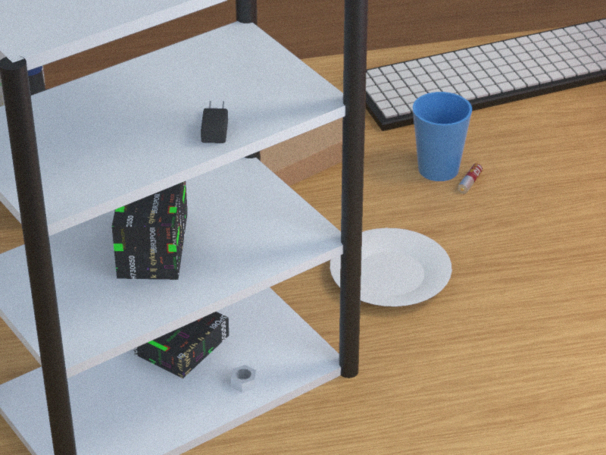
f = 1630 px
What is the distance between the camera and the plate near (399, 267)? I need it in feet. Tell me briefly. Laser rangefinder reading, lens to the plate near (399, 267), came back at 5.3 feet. You said it's 5.3 feet.
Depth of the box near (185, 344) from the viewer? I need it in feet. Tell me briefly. 4.9 feet from the camera.
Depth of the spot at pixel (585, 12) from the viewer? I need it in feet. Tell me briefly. That's 11.3 feet.
